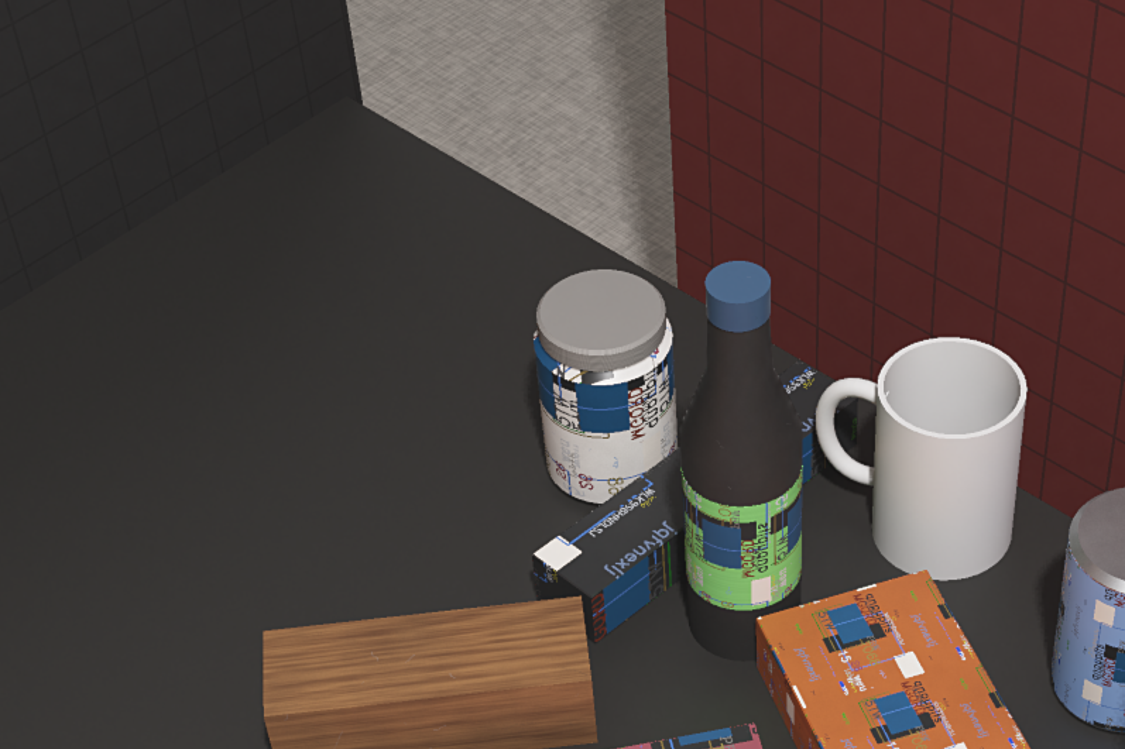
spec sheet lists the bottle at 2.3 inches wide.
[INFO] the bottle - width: 2.3 inches.
